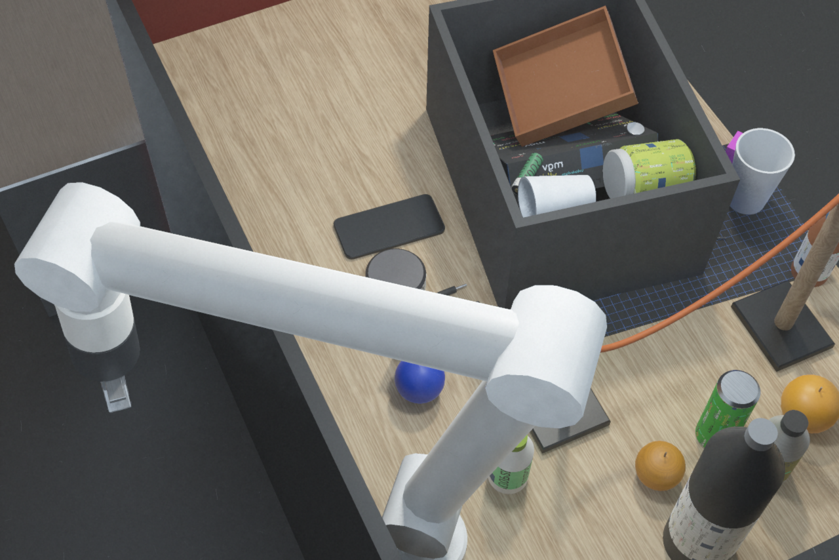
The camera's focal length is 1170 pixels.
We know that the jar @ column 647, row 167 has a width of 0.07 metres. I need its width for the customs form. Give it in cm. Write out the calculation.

Physical span ≈ 7.0 cm (from the question)
There's nothing to calculate: the width is 7.0 cm.
